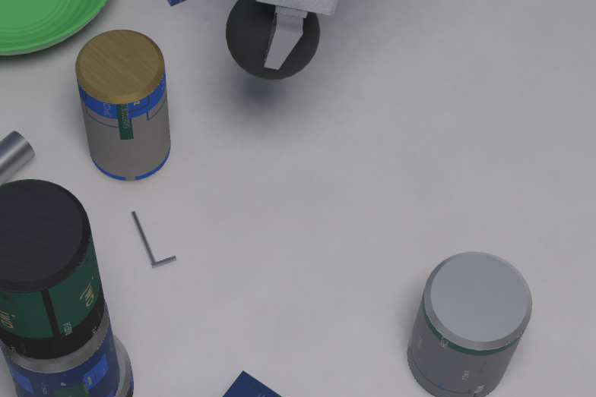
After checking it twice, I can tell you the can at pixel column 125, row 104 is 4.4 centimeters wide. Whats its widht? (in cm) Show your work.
Real span = 4.4 cm (as stated)
There's nothing to calculate: the width is 4.4 cm.
